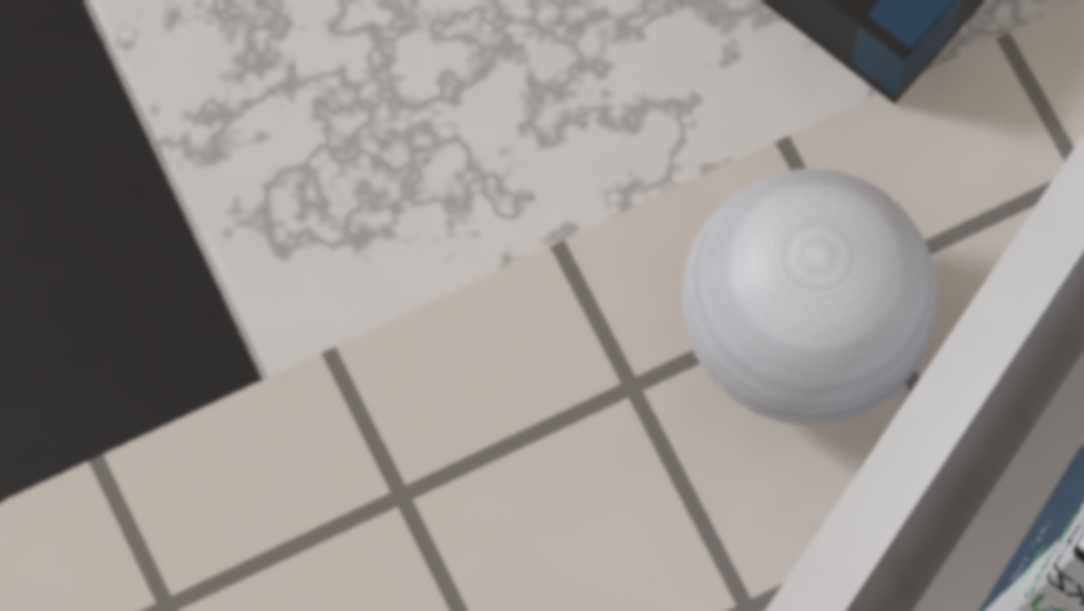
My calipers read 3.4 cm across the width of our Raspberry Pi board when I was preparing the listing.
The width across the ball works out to 5.5 cm.
